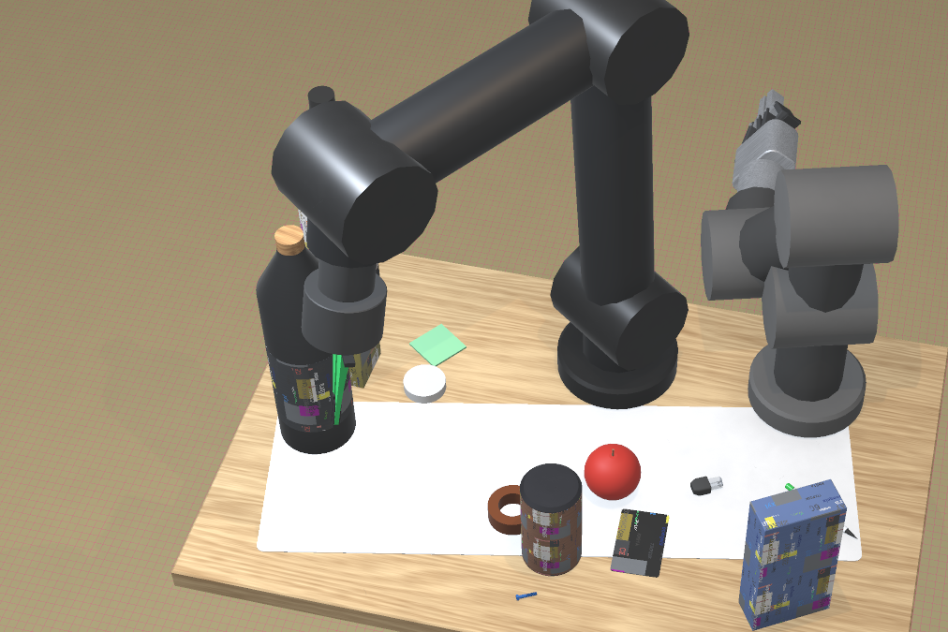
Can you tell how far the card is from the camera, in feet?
I'd estimate 6.8 ft.
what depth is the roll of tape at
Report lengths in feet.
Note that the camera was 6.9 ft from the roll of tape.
From what you told me, 6.9 ft.
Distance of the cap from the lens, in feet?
The camera is 7.4 ft from the cap.
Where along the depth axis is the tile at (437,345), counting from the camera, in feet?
That's 7.5 ft.
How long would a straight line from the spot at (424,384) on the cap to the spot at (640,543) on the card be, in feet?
It comes to 1.1 ft.
